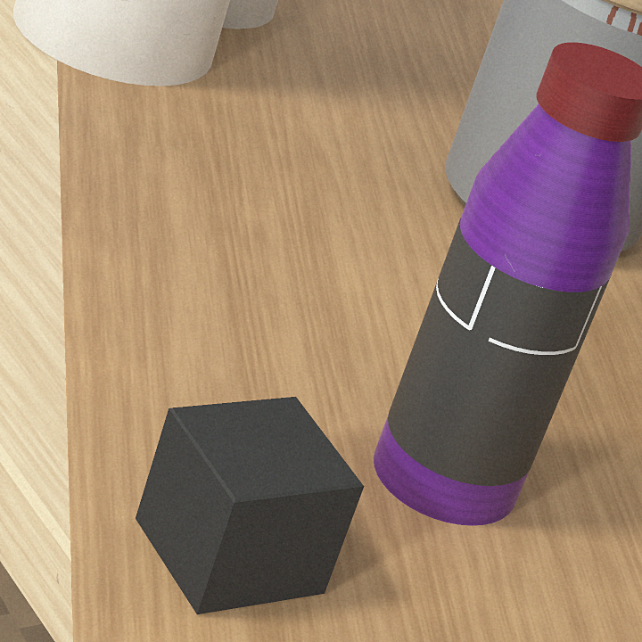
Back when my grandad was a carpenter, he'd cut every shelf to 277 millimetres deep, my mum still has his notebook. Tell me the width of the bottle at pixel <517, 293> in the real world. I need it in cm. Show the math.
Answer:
Depth ≈ 56.6 cm
Endpoints: (447, 254), (595, 313)
Size in the image = √((595 − 447)² + (313 − 254)²) = 159 px
Focal length ≈ 2050 px
Actual size = depth × size in the image / focal length = 56.6 × 159 / 2050 = 4.4 cm
